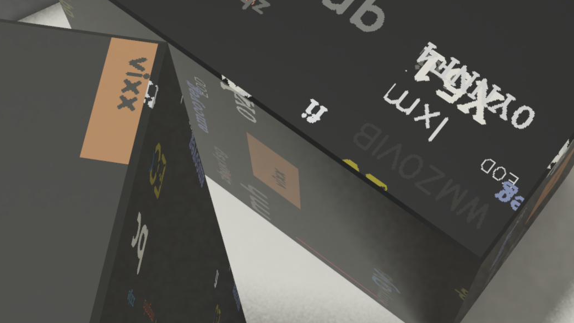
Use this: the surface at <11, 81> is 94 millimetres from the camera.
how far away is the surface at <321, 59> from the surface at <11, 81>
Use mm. roughly 91 mm
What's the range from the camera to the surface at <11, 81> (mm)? 94 mm
